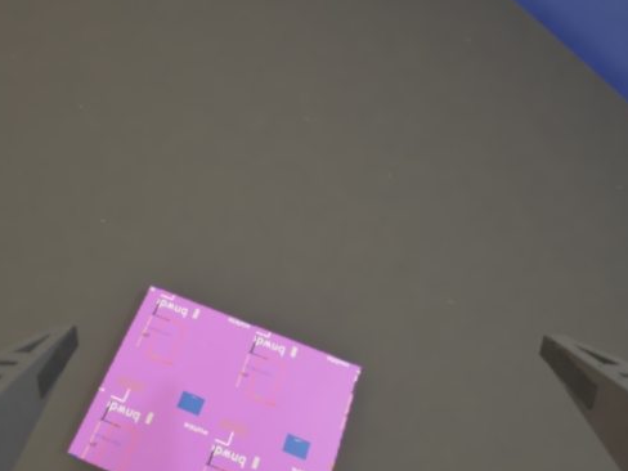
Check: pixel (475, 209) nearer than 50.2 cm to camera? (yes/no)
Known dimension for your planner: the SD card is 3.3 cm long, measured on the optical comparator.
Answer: Yes.
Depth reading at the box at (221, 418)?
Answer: The range from the camera to the box at (221, 418) is 30.8 cm.
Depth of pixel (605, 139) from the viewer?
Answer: The camera sees pixel (605, 139) at a depth of 47.8 cm.
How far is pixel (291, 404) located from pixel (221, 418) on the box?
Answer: Pixel (221, 418) on the box and pixel (291, 404) are 4.6 cm apart.
